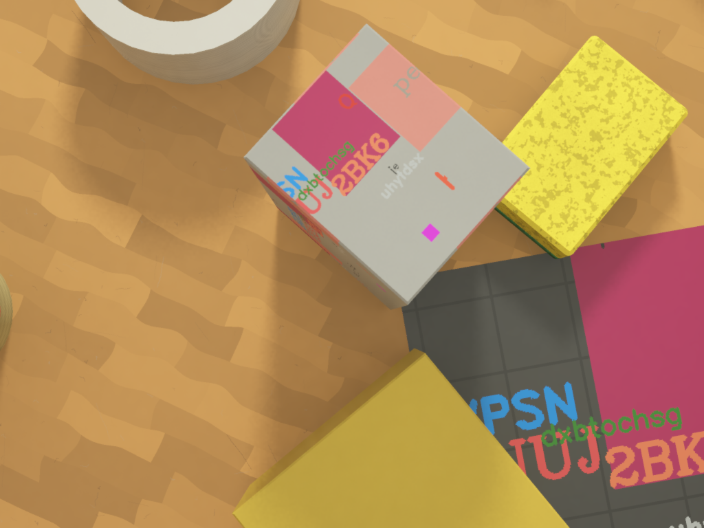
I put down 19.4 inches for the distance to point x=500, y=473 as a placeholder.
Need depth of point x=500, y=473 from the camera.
About 13.8 inches.
